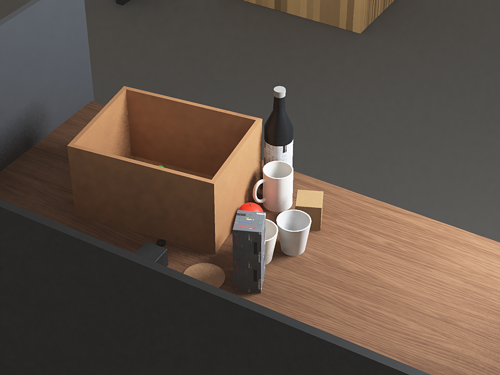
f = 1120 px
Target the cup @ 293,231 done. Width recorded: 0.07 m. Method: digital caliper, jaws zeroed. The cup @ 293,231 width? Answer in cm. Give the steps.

Physical size = 7.0 cm (from the question)
There's nothing to calculate: the width is 7.0 cm.
